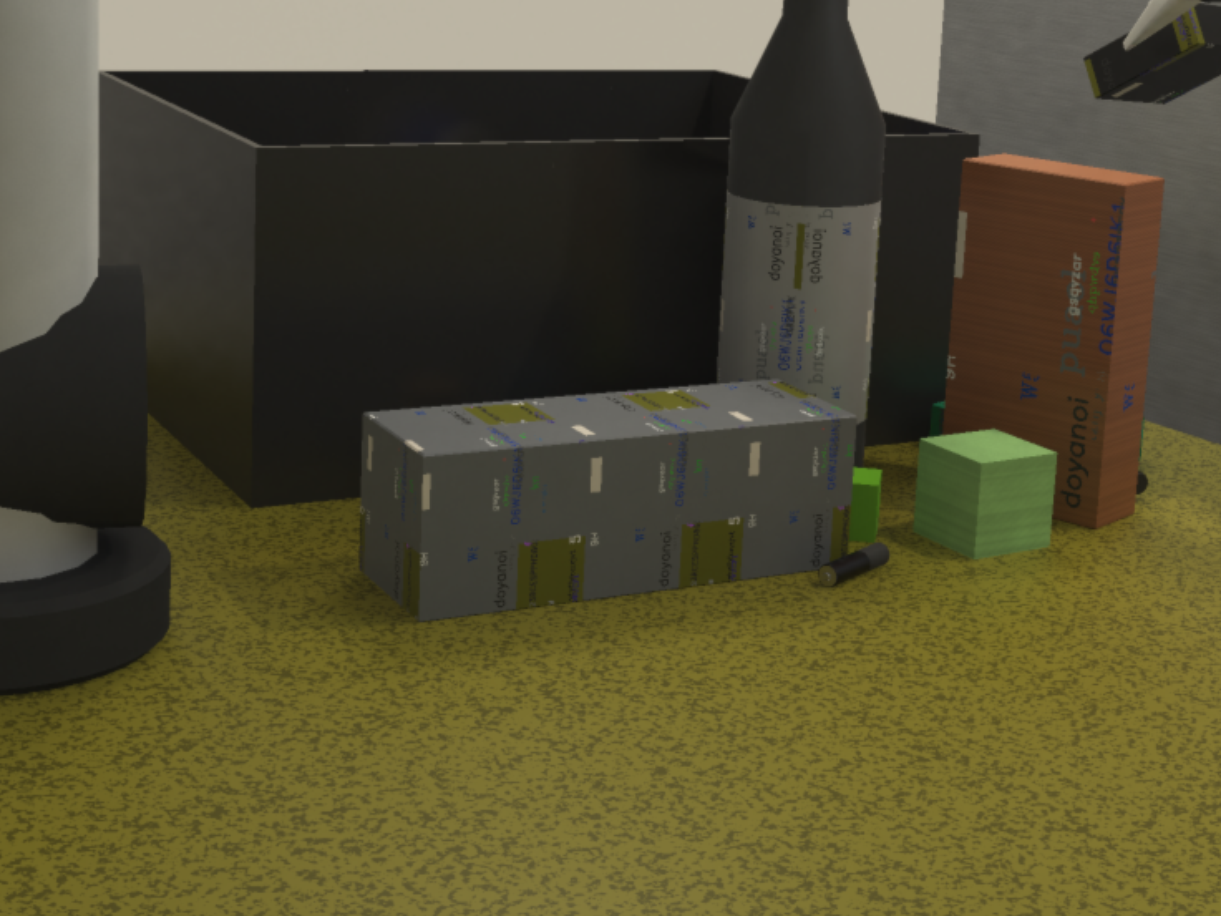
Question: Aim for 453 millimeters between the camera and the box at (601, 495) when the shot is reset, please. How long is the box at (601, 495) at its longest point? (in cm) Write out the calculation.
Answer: Distance from the camera ≈ 98.6 cm
Opposite edges: (360, 519), (851, 480)
Size in the image = sqrt((851 - 360)^2 + (519 - 480)^2) = 493 px
Focal length ≈ 2260 px
Real size = distance from the camera * size in the image / focal length = 98.6 * 493 / 2260 = 21.5 cm
